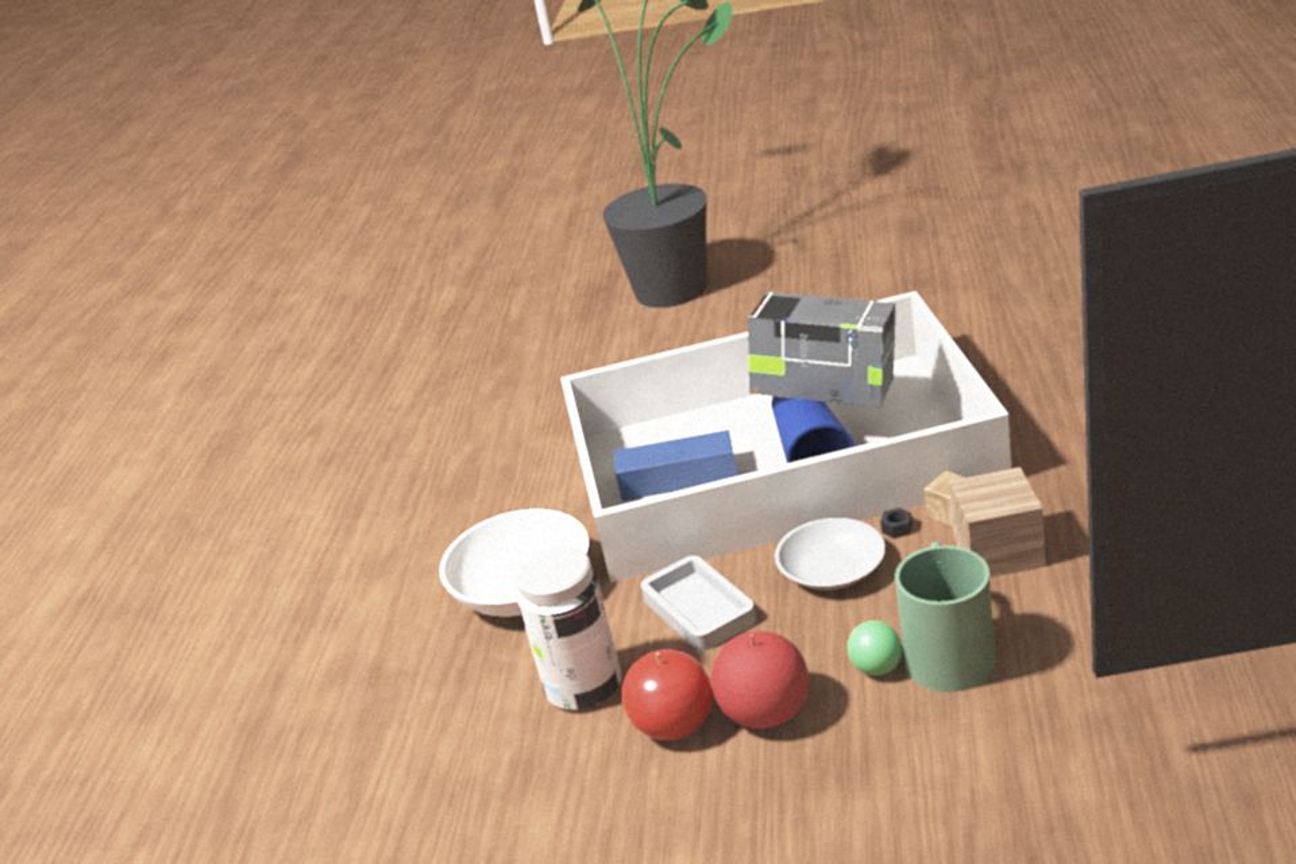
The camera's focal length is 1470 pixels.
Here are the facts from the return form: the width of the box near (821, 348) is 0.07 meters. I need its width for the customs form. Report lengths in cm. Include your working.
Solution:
Actual size ~ 7.0 cm (your figure)
There's nothing to calculate: the width is 7.0 cm.
